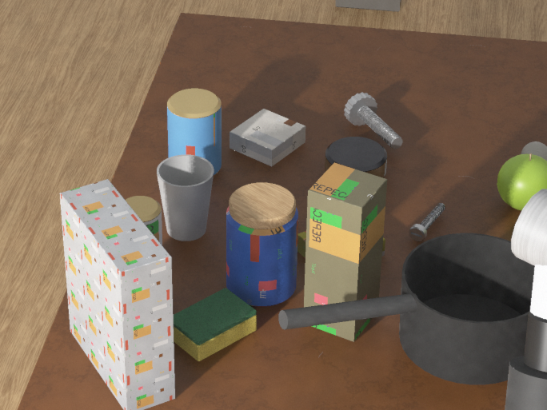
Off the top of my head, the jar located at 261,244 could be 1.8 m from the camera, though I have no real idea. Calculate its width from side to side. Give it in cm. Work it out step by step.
Depth: about 188.2 cm
Edges: (226, 244), (297, 244)
Span in pixels = 297 - 226 = 71 px
Focal length: about 1550 px
True span = depth * span in pixels / focal length = 188.2 * 71 / 1550 = 8.6 cm
